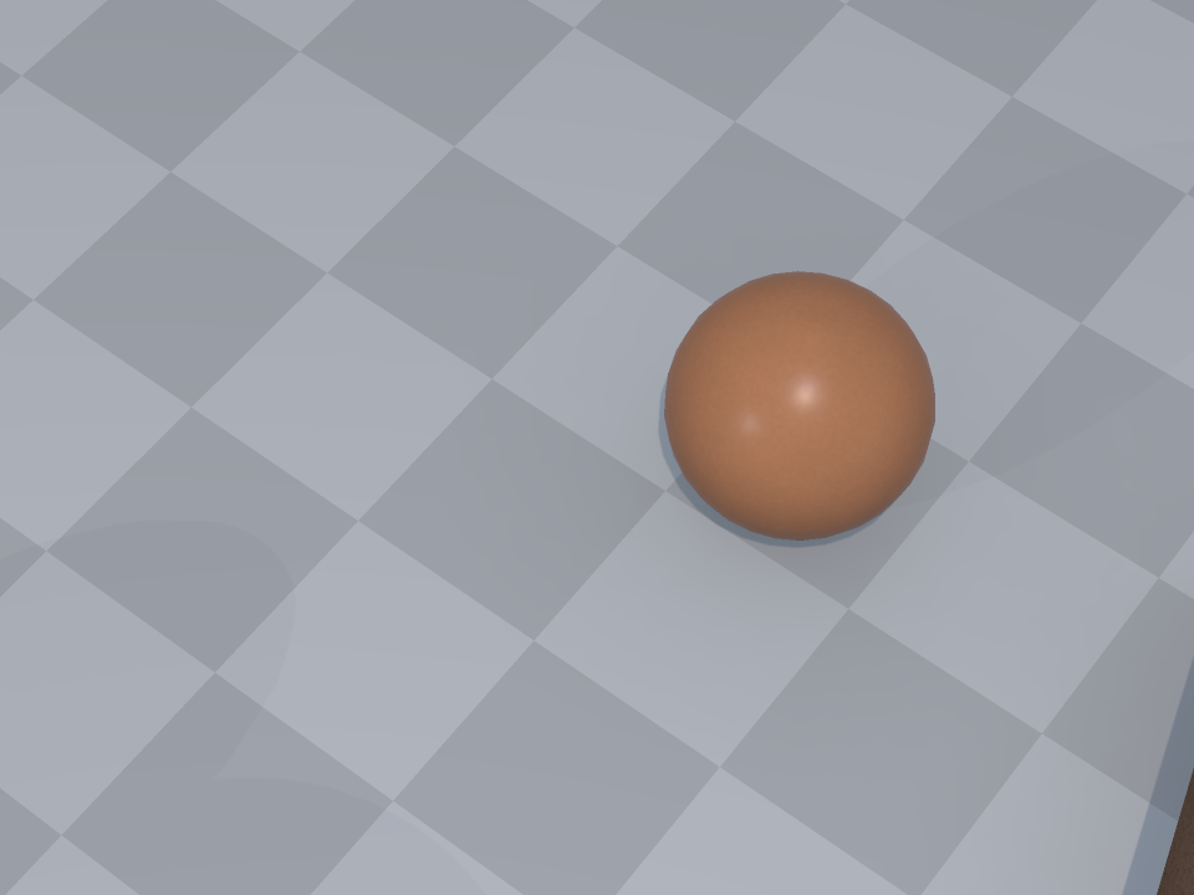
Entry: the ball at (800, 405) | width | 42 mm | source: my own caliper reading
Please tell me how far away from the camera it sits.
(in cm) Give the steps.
Actual span = 4.2 cm, as given
Edge pixels: (704, 500), (895, 309)
Apparent span = √((895 - 704)² + (500 - 309)²) = 270 px
Focal length ≈ 2800 px
Depth = focal length · actual span / apparent span = 2800 · 4.2 / 270 = 43.6 cm
